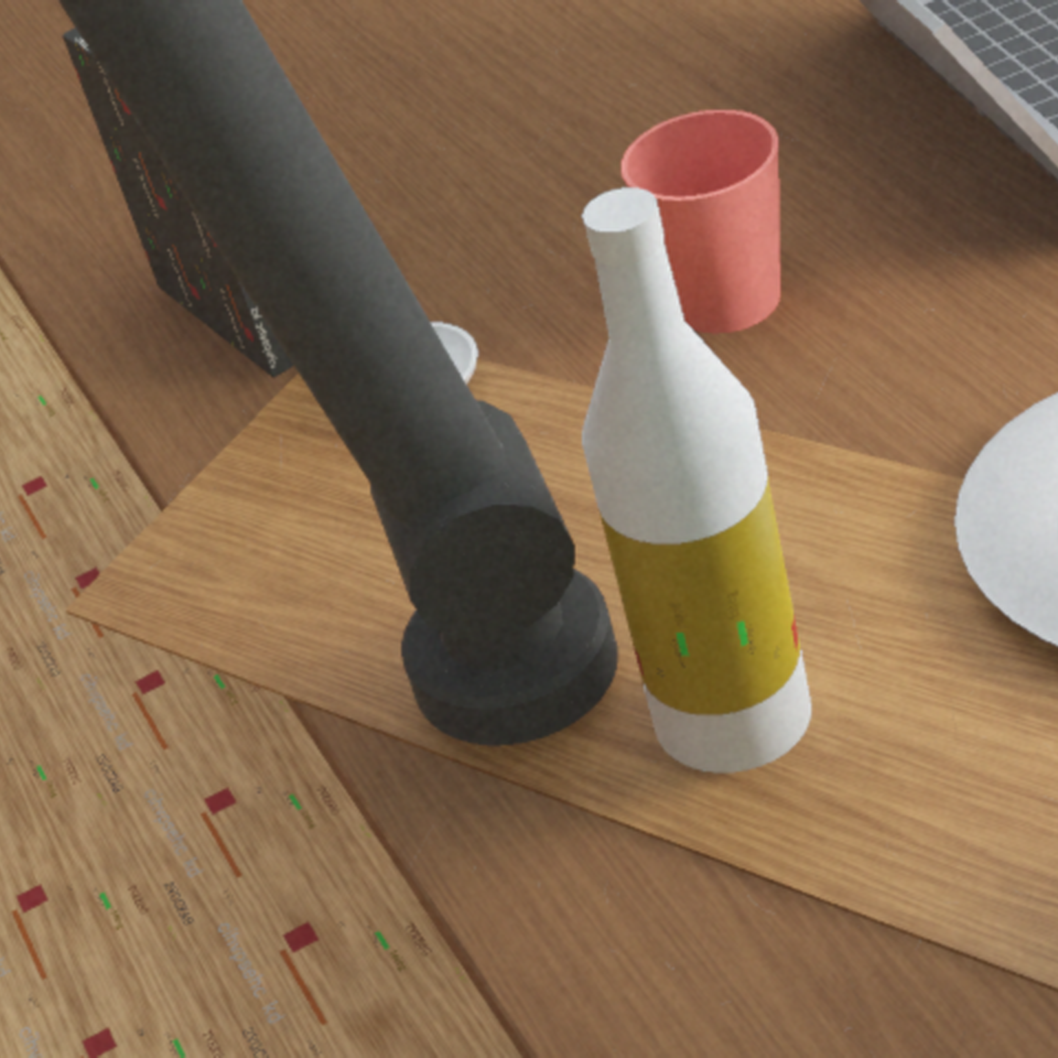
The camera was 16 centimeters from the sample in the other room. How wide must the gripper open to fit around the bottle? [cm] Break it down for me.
Depth ~ 101.6 cm
Edges: (598, 500), (763, 459)
Apparent span = sqrt((763 - 598)**2 + (500 - 459)**2) = 170 px
Focal length ~ 2330 px
Actual span = depth * apparent span / focal length = 101.6 * 170 / 2330 = 7.4 cm
